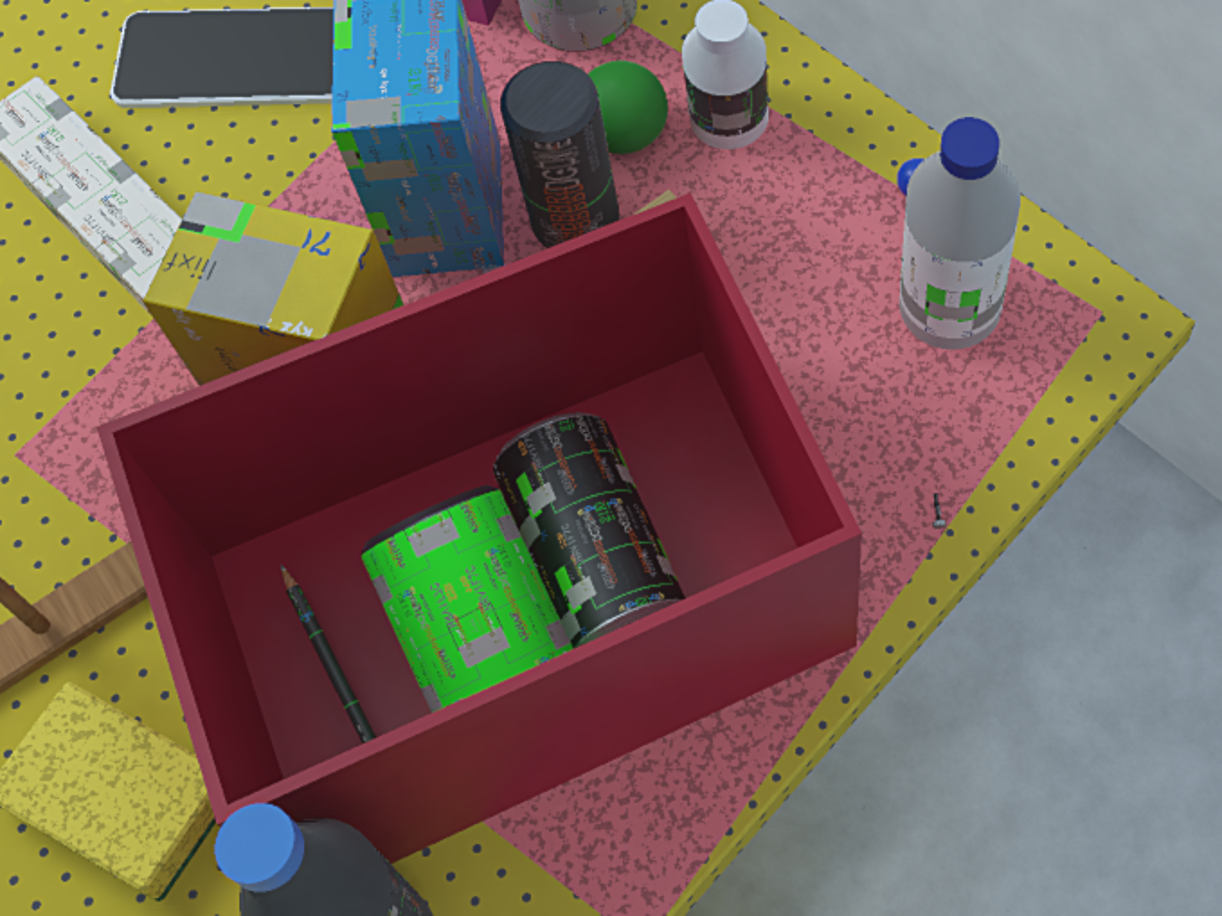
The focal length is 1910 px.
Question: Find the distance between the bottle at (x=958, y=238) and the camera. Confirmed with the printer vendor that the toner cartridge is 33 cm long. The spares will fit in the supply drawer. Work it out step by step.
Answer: True size ≈ 5.9 cm
Endpoints: (903, 227), (1014, 238)
Size in pixels = sqrt((1014 - 903)^2 + (238 - 227)^2) = 112 px
Distance = focal length * true size / size in pixels = 1910 * 5.9 / 112 = 100.6 cm
